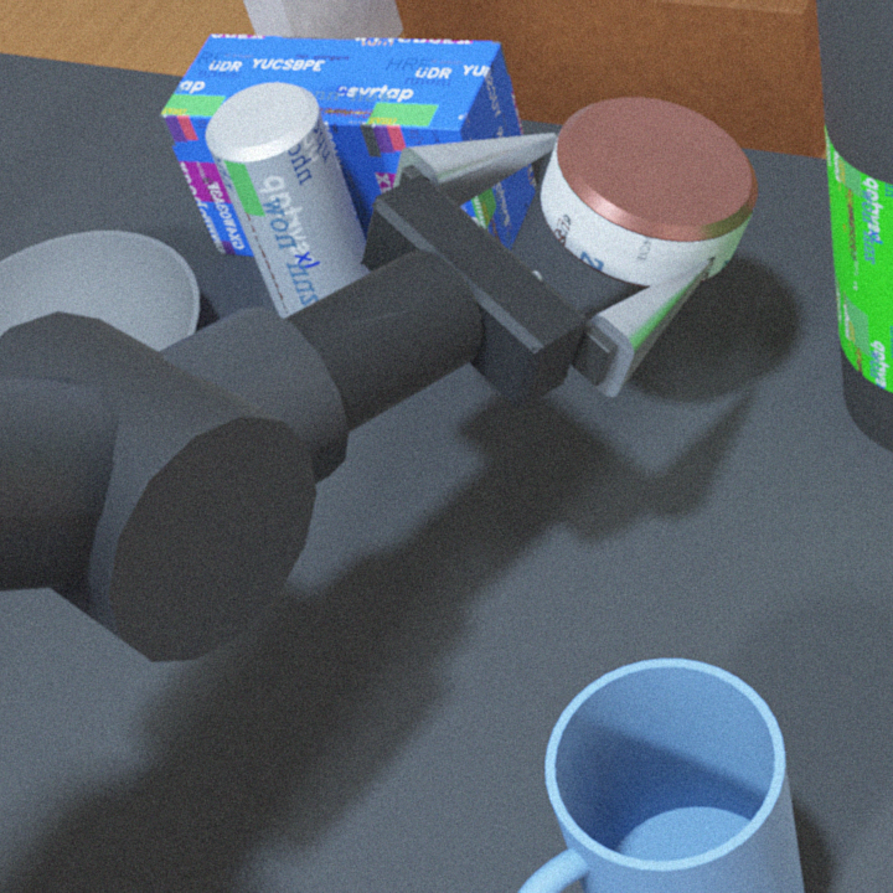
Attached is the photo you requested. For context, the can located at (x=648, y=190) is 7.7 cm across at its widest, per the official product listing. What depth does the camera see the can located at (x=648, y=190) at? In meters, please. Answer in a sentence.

It's 0.639 metres away.

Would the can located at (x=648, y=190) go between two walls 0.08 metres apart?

Yes

